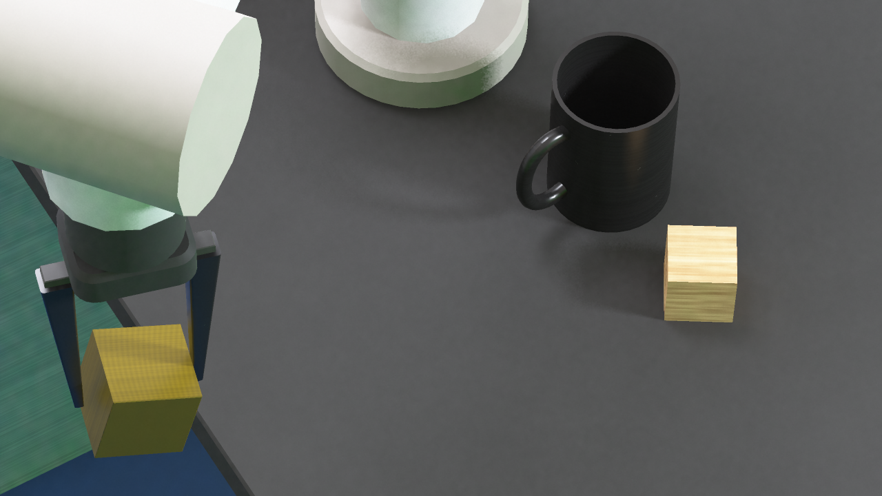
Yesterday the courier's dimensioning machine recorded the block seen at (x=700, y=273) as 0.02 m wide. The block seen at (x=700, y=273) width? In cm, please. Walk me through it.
Actual span = 2.0 cm (as stated)
So the width is 2.0 cm.
